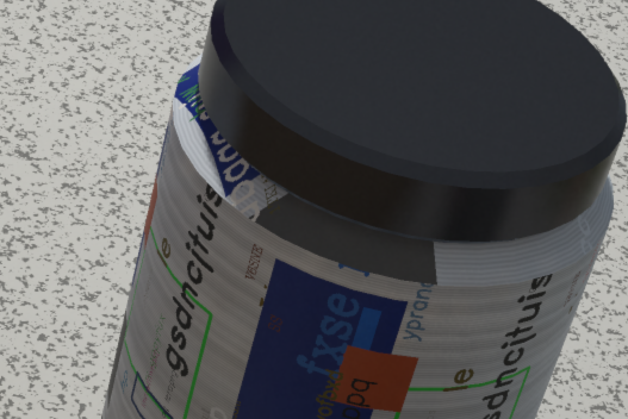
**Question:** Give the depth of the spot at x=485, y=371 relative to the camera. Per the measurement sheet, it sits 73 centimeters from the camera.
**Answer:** 73 centimeters, as you mentioned.

